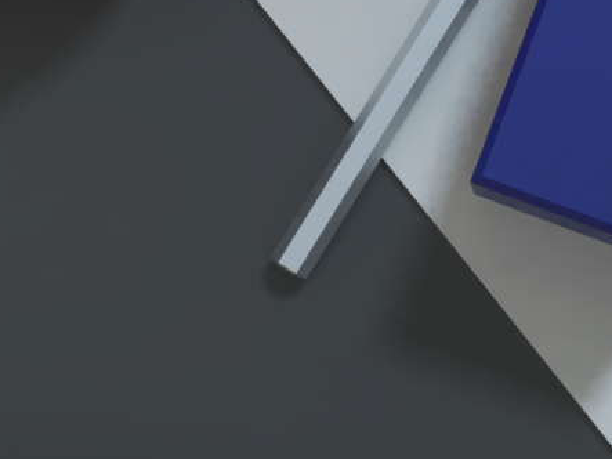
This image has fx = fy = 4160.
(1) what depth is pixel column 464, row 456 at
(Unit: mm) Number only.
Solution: 617
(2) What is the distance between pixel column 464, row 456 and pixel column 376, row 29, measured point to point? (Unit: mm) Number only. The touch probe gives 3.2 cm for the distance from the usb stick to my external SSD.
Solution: 65
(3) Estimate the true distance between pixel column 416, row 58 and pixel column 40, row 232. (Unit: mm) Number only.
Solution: 62
